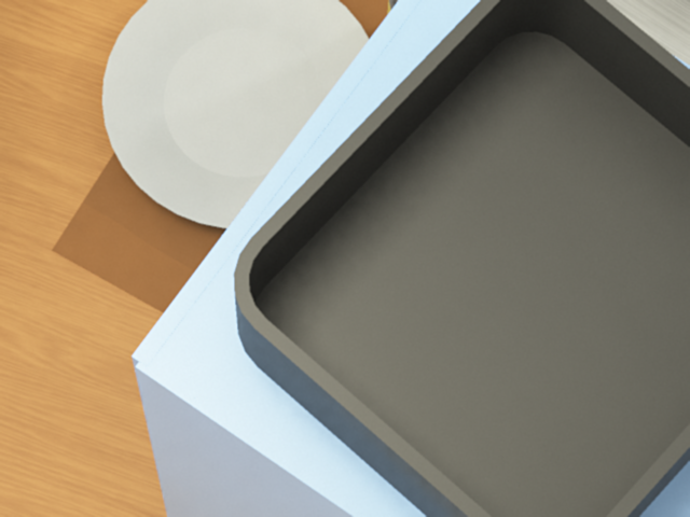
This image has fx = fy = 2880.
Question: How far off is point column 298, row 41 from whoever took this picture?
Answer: approx. 2.14 metres

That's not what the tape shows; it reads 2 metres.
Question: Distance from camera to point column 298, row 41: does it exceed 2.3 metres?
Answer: no

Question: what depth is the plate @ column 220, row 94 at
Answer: approx. 1.99 metres

